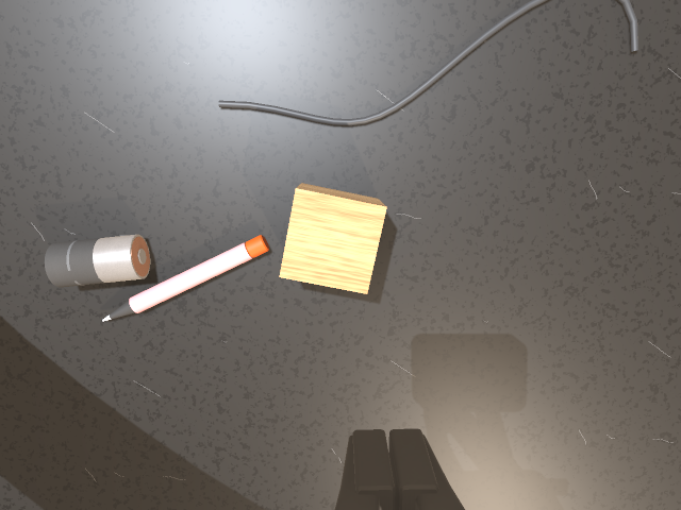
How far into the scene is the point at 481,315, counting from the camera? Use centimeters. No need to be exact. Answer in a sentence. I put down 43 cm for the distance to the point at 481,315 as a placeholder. Along the camera's viewing axis, the point at 481,315 is 37 cm out.
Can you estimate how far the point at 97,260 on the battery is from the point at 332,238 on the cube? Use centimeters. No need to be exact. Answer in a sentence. As the crow flies, the point at 332,238 on the cube to the point at 97,260 on the battery is 17 cm.
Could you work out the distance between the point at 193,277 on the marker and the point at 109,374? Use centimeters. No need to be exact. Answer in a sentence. Between the point at 193,277 on the marker and the point at 109,374, the distance is 12 cm.
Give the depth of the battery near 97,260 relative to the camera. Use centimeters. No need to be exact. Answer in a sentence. The battery near 97,260 has a depth from the camera of 32 cm.
